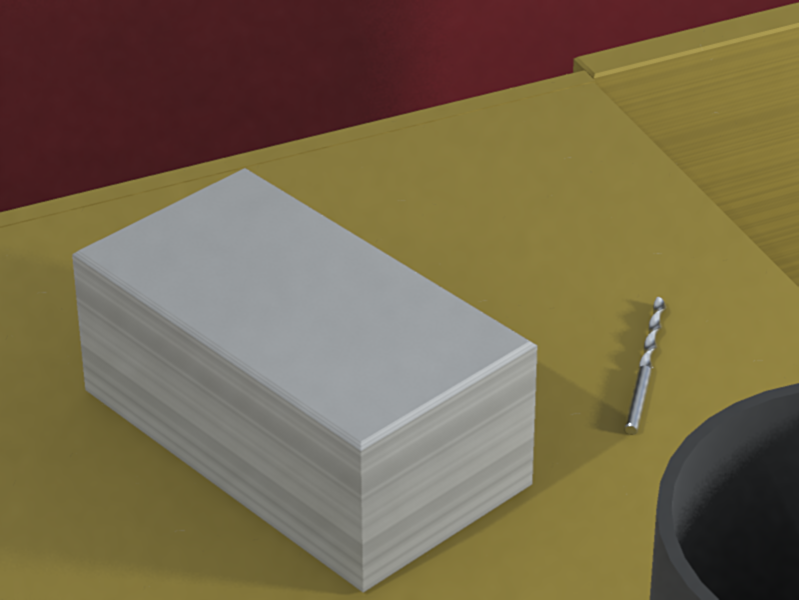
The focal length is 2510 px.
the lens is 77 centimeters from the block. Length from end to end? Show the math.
Distance ≈ 77.0 cm (your figure)
Edges: (121, 229), (498, 504)
Apparent size = √((498 − 121)² + (504 − 229)²) = 467 px
True size = distance × apparent size ÷ focal length = 77.0 × 467 ÷ 2510 = 14.3 cm
